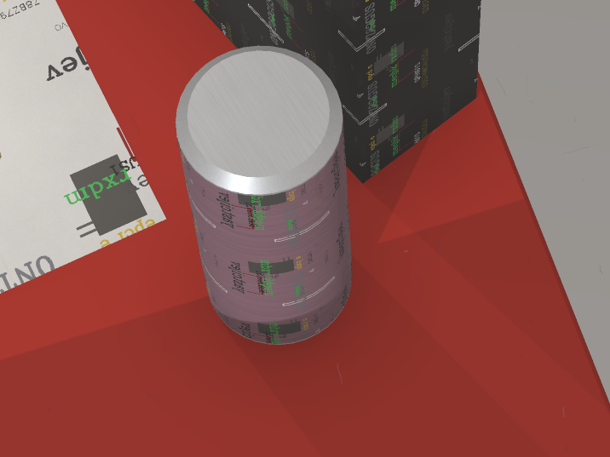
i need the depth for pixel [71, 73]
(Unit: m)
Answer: 0.937
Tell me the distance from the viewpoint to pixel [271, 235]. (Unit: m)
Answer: 0.797
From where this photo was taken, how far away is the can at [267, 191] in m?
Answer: 0.768
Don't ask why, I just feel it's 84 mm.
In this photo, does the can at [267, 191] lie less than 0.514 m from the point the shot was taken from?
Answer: No
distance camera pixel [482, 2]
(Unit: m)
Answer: 1.93
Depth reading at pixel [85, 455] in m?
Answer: 0.872
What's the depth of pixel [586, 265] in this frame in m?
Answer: 1.833
